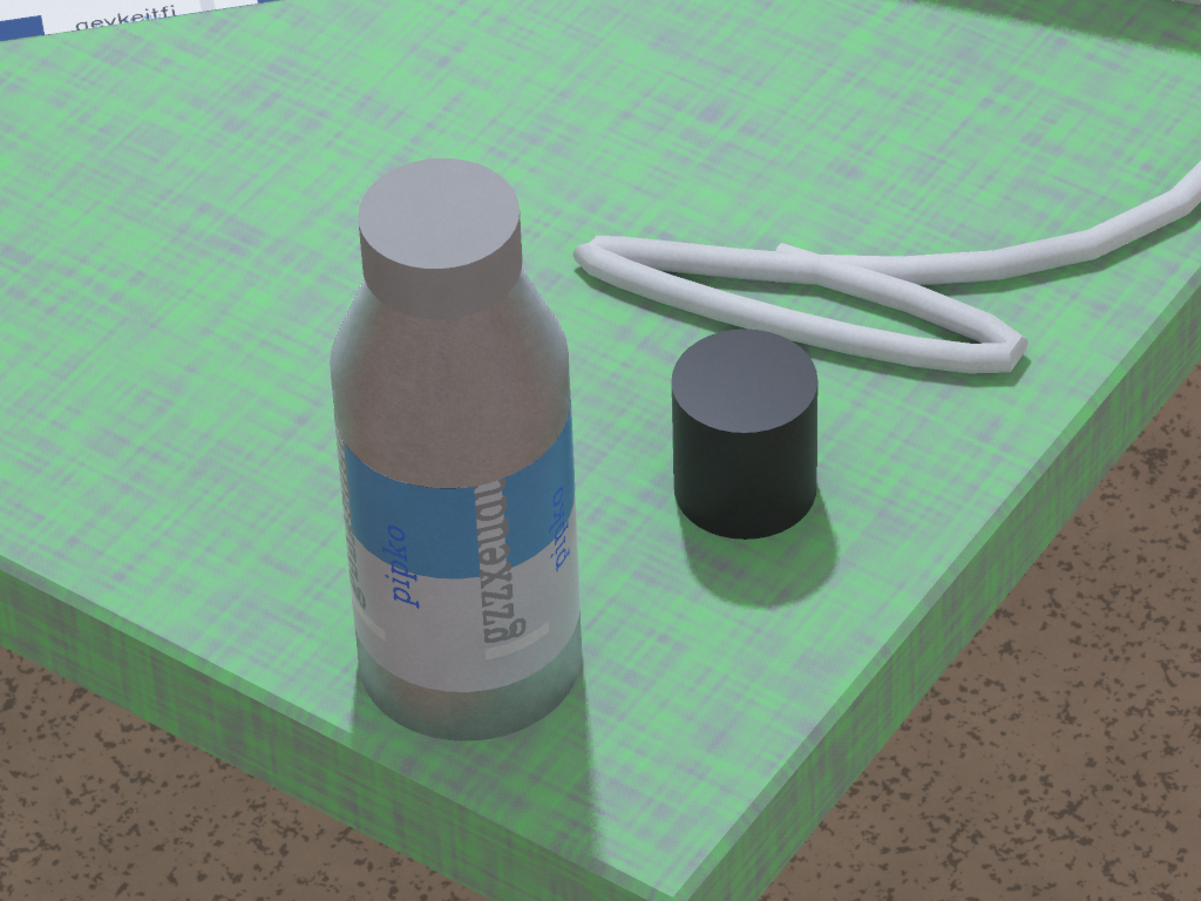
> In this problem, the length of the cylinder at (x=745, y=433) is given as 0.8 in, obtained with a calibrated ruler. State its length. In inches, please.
0.8 in
